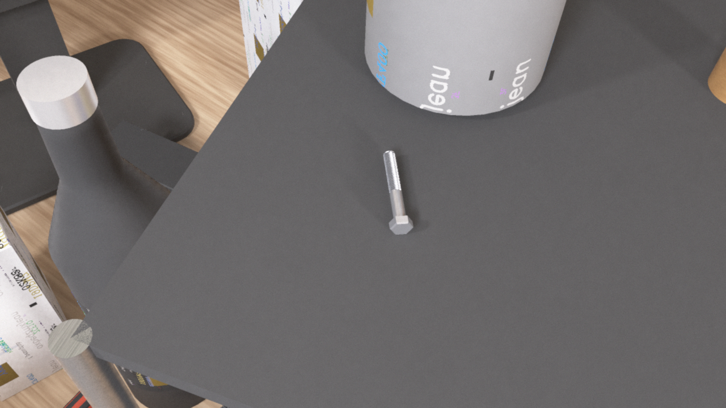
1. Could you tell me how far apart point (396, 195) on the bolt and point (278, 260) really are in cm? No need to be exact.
Roughly 5 cm.
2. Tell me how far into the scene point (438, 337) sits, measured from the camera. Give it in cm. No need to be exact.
The depth is 24 cm.
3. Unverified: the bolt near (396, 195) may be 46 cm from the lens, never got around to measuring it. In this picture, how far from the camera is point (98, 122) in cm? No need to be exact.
That's 32 cm.
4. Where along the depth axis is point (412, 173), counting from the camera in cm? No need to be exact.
28 cm from the camera.
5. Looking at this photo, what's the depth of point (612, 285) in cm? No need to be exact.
Close to 25 cm.
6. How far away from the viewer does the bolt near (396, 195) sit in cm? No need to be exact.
27 cm or so.
